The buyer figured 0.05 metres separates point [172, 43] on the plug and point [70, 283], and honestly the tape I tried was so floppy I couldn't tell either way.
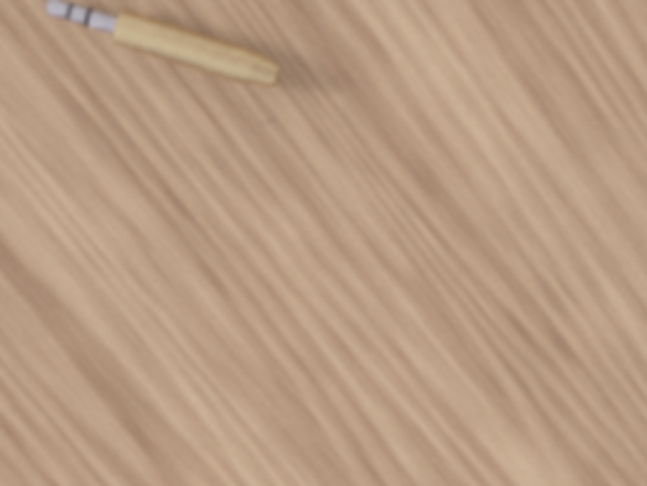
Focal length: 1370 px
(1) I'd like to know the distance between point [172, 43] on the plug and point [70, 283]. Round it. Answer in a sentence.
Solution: Going straight from point [172, 43] on the plug to point [70, 283] covers 0.06 metres.
